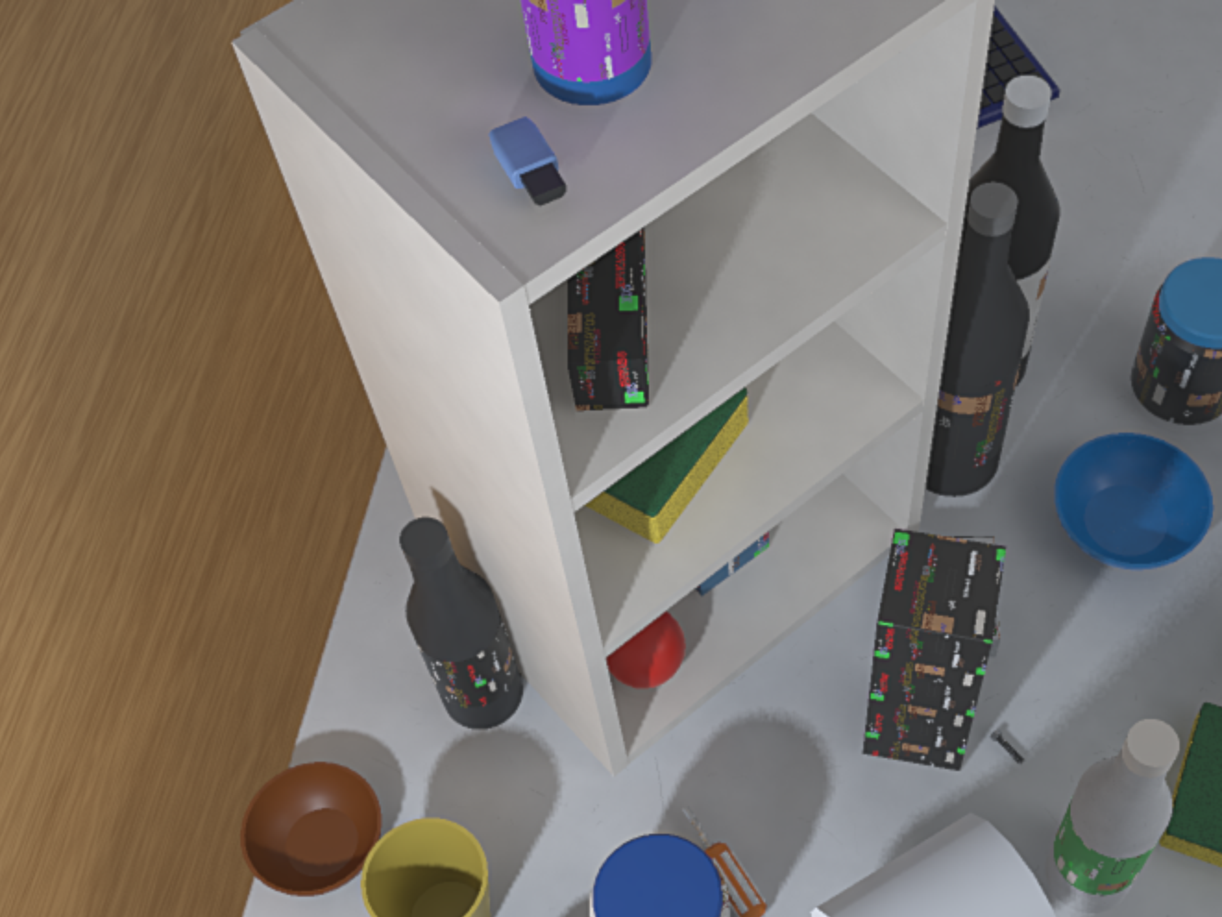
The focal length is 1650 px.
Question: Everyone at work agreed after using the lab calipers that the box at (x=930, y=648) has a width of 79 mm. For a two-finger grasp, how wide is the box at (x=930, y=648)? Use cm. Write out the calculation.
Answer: Physical size = 7.9 cm (as stated)
No estimate is needed, so the answer is 7.9 cm.
